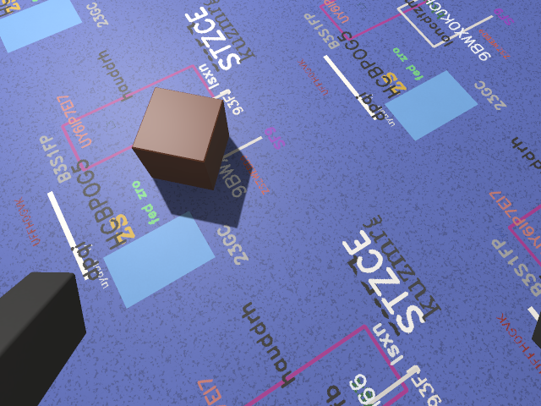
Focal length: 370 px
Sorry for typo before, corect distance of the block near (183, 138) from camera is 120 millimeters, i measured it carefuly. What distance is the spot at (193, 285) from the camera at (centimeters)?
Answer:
12.8 cm
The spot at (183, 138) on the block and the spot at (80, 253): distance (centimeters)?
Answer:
5.5 cm
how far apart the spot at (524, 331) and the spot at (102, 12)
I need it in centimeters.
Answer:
20.9 cm
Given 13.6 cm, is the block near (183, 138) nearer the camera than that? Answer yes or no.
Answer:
yes
